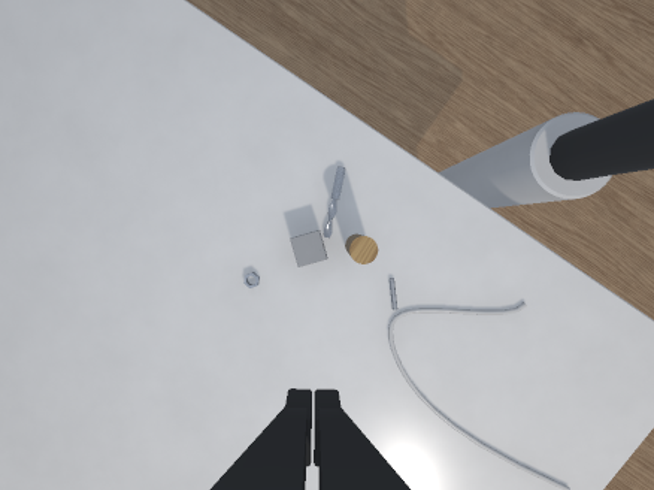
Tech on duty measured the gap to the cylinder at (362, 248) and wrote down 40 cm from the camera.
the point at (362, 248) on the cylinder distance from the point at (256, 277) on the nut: 16 cm
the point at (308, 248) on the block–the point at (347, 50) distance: 118 cm
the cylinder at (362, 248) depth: 40 cm
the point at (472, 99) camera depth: 140 cm
